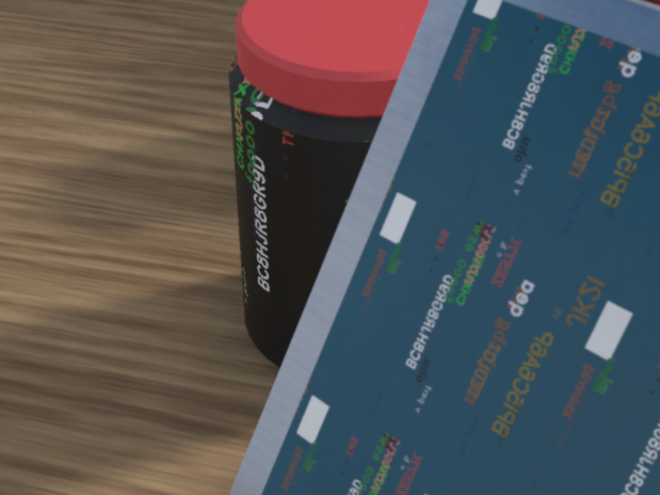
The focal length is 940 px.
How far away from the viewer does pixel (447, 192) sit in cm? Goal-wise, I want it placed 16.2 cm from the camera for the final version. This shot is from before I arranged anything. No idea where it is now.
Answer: 20.4 cm
